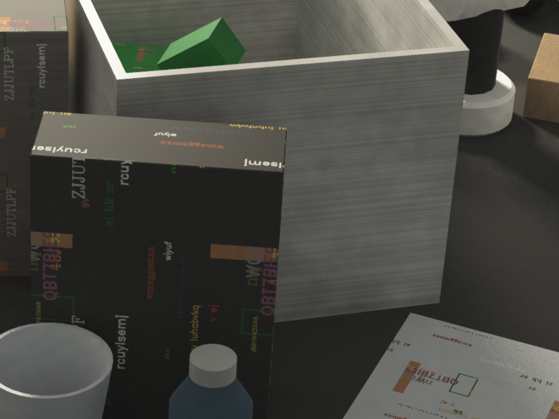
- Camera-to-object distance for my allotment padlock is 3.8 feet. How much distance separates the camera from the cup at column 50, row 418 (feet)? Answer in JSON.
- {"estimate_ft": 4.1}
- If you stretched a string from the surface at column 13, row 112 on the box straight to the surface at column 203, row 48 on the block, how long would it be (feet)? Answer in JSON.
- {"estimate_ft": 0.5}
